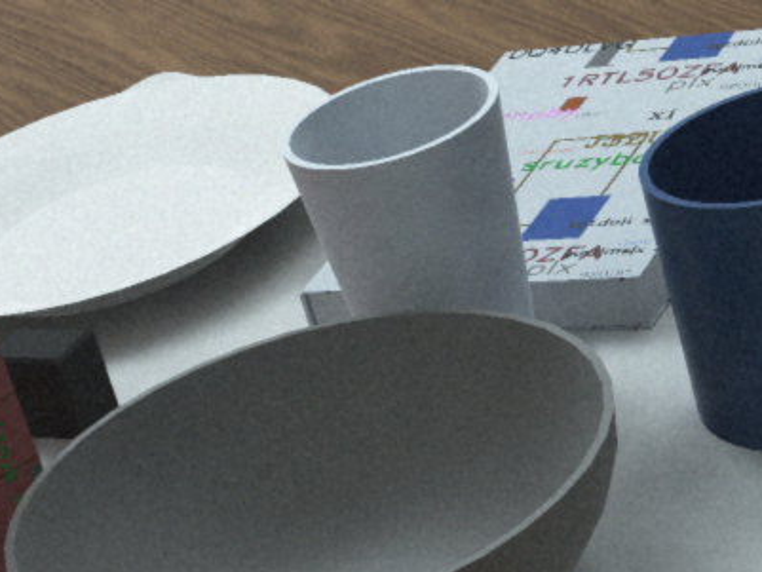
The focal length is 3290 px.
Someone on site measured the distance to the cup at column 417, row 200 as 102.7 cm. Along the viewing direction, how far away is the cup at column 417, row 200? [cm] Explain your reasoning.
Distance = 102.7 cm (given)
There's nothing to calculate: the depth is 102.7 cm.
